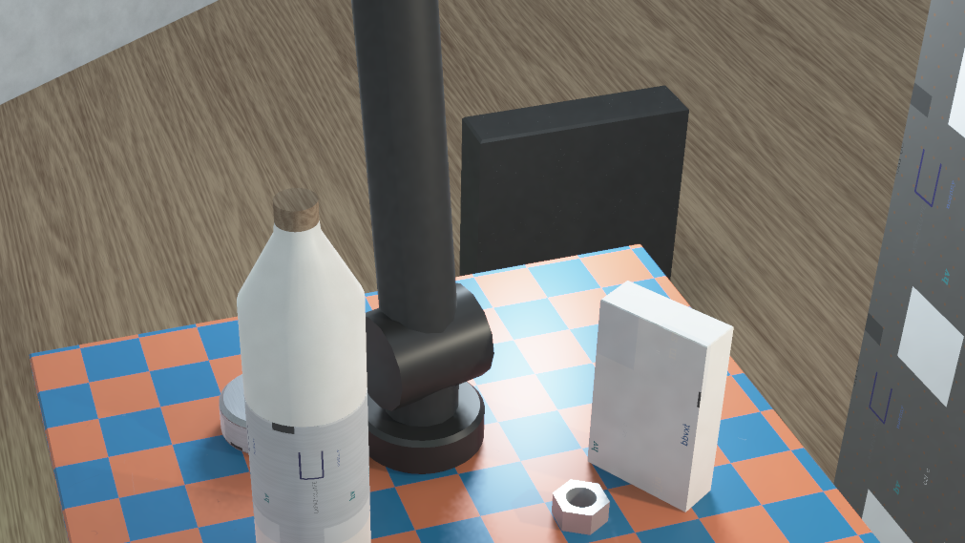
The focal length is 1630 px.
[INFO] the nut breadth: 4.3cm
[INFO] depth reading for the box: 124cm
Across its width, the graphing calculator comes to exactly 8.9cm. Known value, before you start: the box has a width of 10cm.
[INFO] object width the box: 10cm
